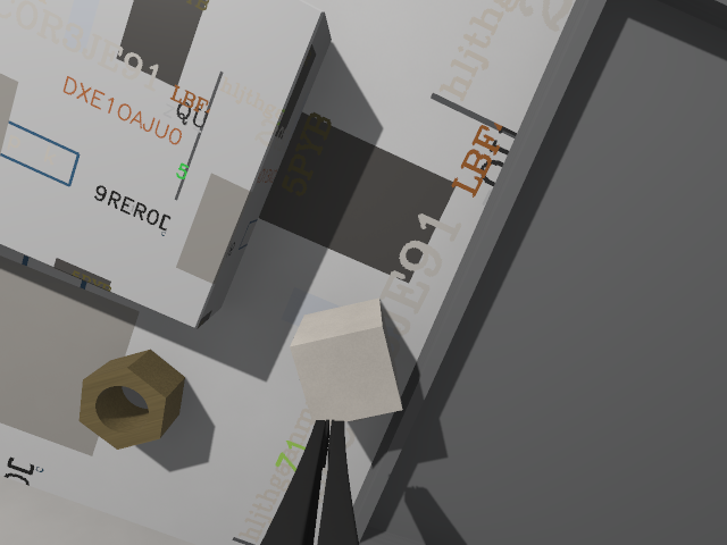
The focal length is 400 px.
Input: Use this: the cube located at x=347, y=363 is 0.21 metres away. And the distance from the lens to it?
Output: 0.21 metres
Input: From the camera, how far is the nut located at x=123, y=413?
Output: Roughly 0.261 metres
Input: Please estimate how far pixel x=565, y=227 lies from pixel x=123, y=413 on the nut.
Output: Roughly 0.306 metres
